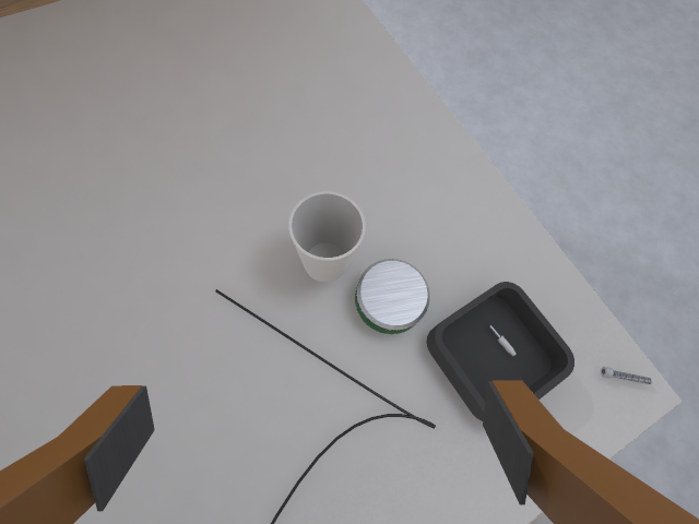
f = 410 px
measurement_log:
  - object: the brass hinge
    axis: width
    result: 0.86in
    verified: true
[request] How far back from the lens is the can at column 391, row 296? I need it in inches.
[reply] 18.1in.
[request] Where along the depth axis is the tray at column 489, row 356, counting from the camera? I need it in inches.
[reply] 18.8in.
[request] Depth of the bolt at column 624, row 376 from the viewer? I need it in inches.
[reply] 18.6in.
